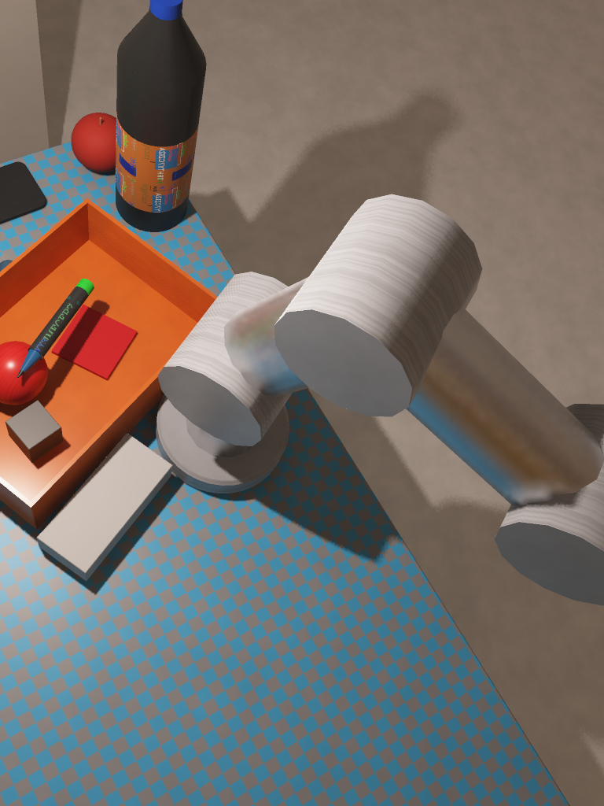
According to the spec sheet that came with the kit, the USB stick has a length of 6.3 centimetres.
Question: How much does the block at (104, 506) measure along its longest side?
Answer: 14.2 centimetres.

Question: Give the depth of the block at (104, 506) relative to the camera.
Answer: It's 86.8 centimetres away.

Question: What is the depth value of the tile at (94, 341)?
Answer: The tile at (94, 341) sits about 96.9 centimetres away.

